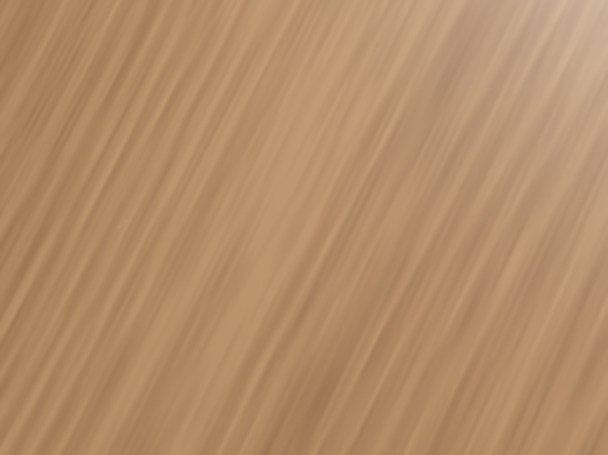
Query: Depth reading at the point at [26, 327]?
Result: Approximately 12 in.
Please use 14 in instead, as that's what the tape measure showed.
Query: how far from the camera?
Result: 14 in.
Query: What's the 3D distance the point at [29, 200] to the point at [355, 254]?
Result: Approximately 3.3 in.
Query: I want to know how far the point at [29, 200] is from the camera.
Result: Approximately 14.3 in.
